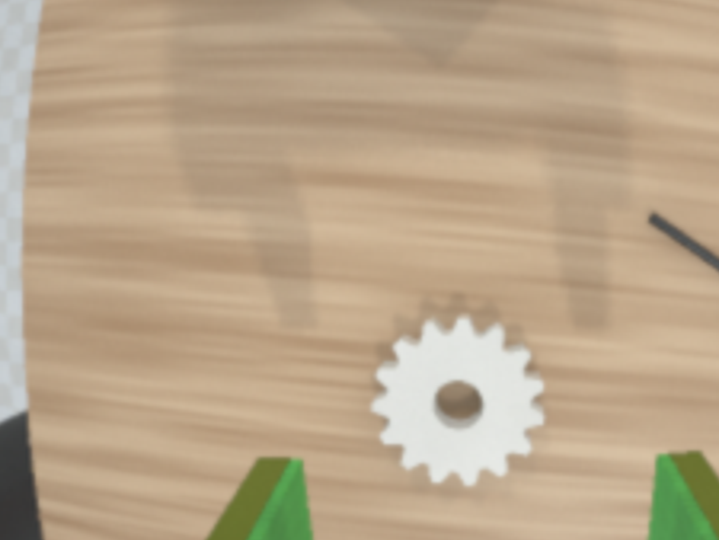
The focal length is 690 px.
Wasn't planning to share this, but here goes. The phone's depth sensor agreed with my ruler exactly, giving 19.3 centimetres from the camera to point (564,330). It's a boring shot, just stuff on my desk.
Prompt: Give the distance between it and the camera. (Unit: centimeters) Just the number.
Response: 19.3

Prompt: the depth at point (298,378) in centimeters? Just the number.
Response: 21

